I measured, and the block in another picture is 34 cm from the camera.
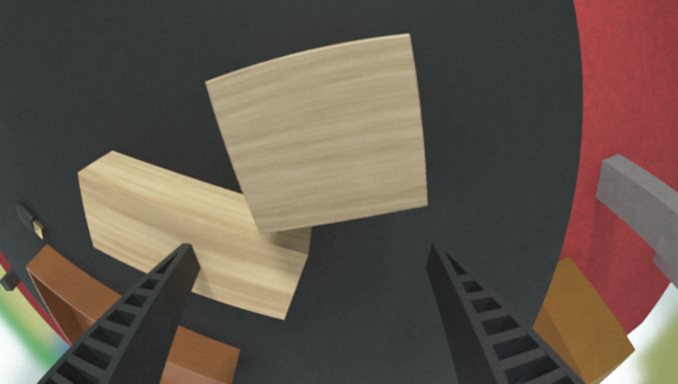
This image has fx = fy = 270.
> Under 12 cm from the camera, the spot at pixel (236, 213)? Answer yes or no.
Yes
